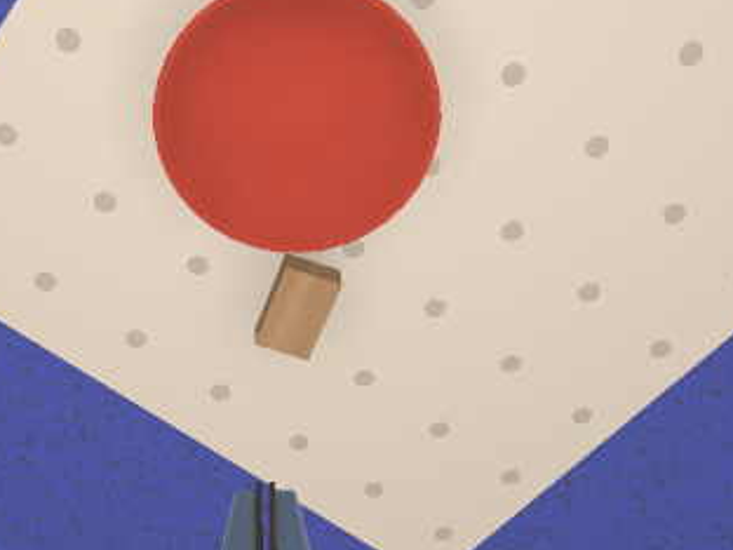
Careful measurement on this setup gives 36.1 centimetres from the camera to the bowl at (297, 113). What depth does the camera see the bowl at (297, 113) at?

36.1 centimetres.

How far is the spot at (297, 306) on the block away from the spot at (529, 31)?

17.7 centimetres.

